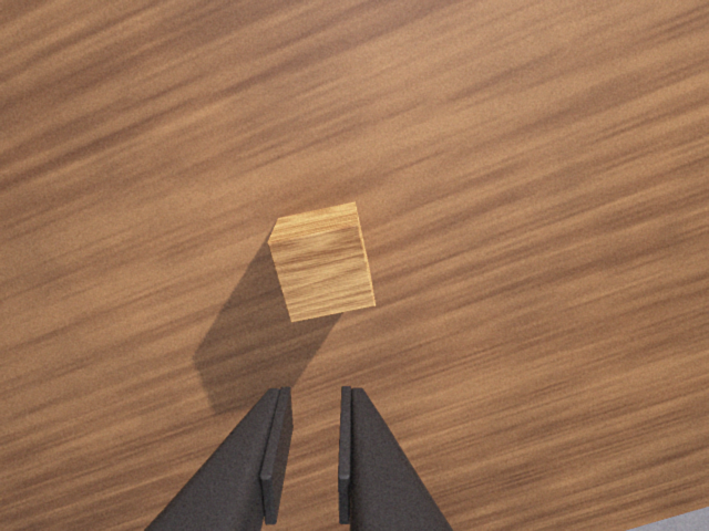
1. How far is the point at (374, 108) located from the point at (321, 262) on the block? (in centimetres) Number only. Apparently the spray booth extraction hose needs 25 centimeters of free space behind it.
8
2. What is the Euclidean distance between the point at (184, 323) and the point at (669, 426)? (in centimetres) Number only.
30
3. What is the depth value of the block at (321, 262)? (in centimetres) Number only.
20
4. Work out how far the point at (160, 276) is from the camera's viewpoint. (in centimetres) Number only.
24
